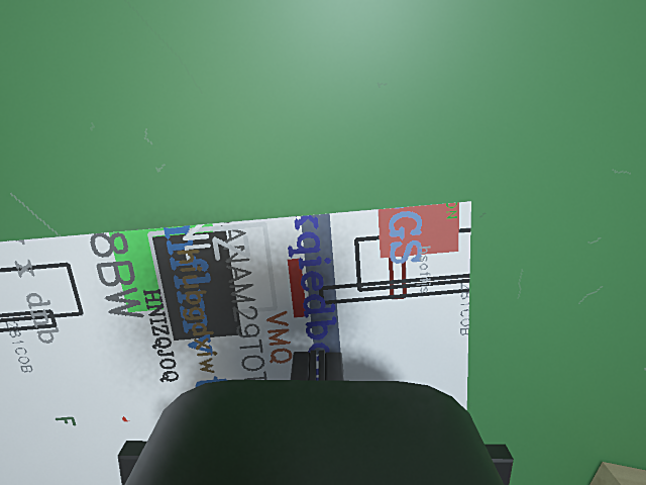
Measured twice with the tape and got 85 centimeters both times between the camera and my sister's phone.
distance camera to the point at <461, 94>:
14.1 centimeters.
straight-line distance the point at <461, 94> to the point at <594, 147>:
4.8 centimeters.
